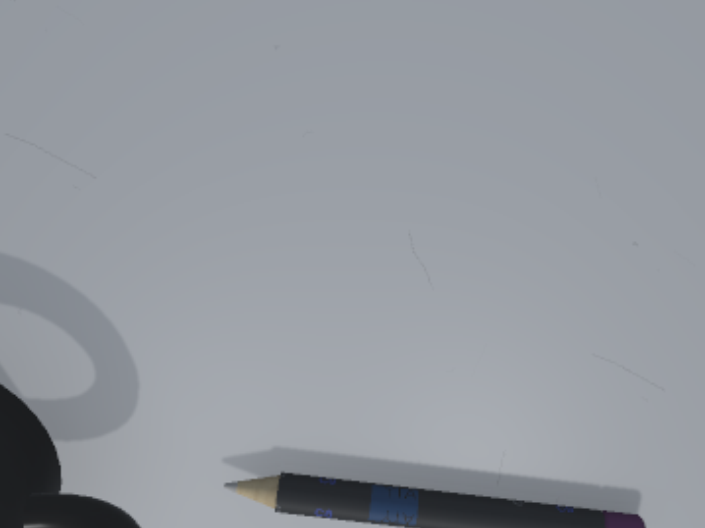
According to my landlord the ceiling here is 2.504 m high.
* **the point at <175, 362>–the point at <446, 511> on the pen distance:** 0.081 m
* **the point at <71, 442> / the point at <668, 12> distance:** 0.185 m
